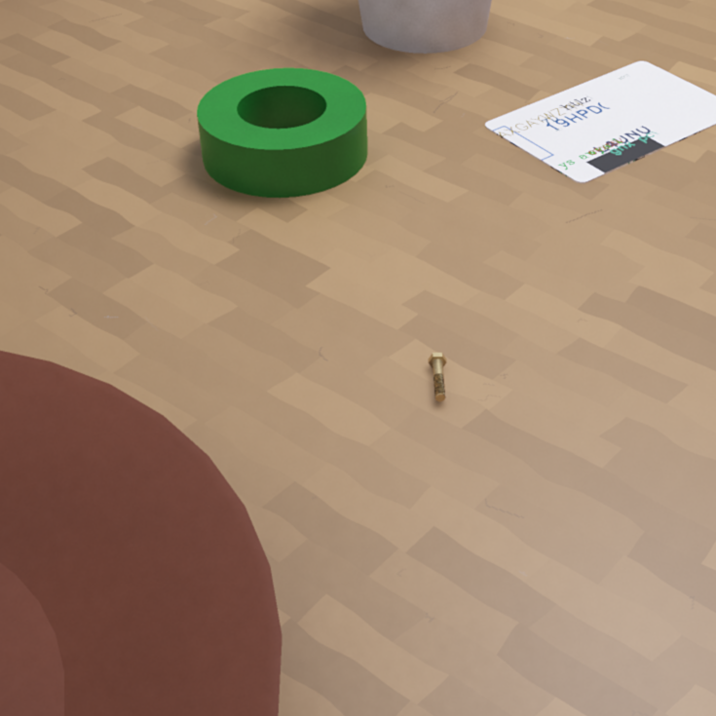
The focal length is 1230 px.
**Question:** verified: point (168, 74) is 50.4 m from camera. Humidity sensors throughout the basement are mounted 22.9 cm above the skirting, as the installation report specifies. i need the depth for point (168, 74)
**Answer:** 50.4 m can't be right. It looks like about 50.4 cm.

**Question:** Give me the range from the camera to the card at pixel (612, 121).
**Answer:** 46.4 cm

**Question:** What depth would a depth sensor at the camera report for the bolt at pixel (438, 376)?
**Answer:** 34.8 cm

